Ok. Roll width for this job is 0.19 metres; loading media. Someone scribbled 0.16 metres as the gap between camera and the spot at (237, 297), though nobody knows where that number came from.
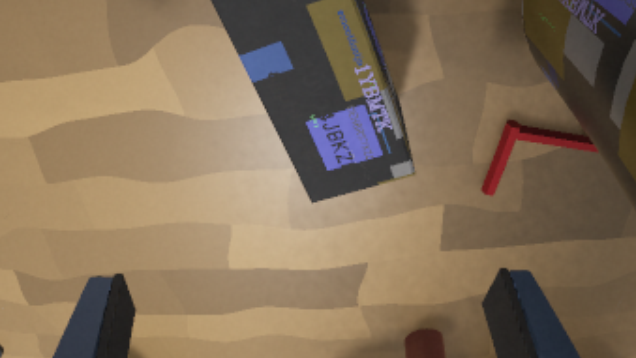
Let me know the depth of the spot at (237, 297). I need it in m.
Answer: around 0.237 metres
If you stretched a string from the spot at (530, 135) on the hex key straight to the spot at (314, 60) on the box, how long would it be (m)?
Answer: around 0.093 metres
